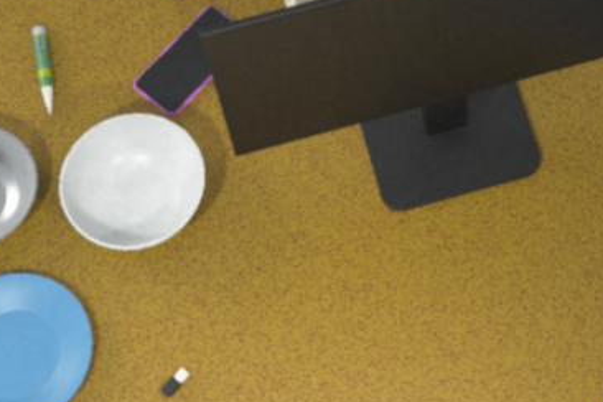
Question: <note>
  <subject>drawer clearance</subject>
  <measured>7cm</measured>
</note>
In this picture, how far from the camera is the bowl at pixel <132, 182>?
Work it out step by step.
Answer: Real span ≈ 18.5 cm
Edges: (81, 232), (183, 130)
Span in pixels = sqrt((183 - 81)^2 + (232 - 130)^2) = 144 px
Focal length ≈ 1710 px
Depth = focal length * real span / span in pixels = 1710 * 18.5 / 144 = 219.7 cm
